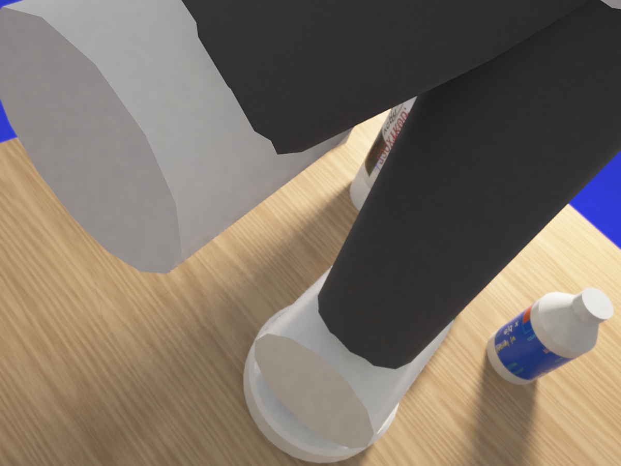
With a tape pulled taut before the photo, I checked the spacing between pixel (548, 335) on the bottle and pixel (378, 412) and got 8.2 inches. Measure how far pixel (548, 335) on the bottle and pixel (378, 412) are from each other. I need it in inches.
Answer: Using the given value, 8.2 inches.
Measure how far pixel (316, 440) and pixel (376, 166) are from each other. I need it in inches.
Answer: Straight line: 10.6 inches.
